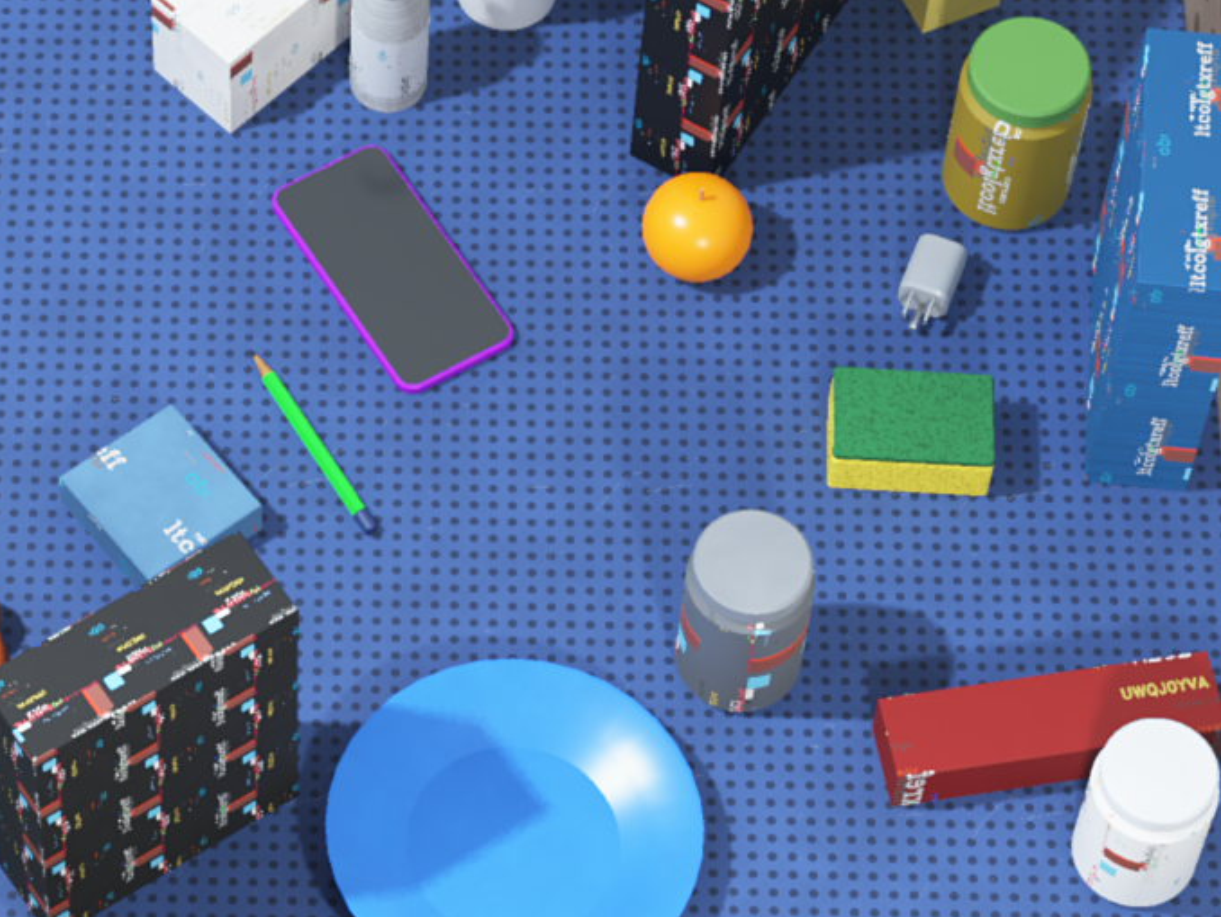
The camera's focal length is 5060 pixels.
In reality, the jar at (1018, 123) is 0.07 metres wide.
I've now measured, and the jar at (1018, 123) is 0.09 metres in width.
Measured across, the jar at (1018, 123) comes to 0.09 metres.
